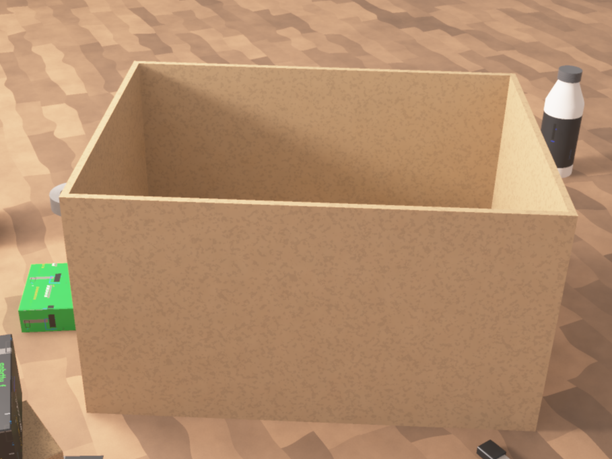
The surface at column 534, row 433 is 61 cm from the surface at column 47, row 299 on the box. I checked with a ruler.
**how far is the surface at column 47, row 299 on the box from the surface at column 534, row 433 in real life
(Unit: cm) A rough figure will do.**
61 cm.

